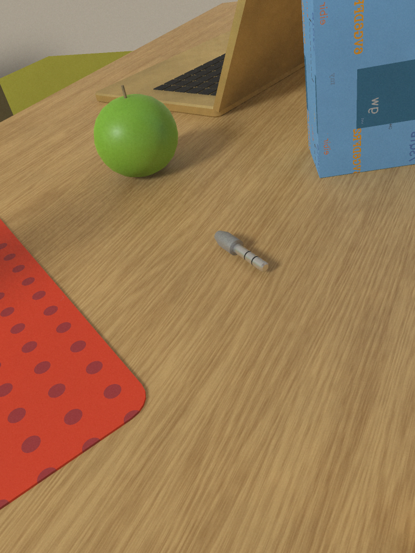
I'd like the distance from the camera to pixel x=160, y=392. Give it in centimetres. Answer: 23.4 centimeters
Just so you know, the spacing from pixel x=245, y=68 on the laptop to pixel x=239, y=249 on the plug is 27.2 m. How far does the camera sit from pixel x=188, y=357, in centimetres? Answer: 24.9 centimeters
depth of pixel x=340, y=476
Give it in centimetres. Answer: 18.6 centimeters
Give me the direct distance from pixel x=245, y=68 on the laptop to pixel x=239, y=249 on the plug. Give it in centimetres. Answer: About 27.2 centimeters, going by the photo. Is 27.2 m a typo?
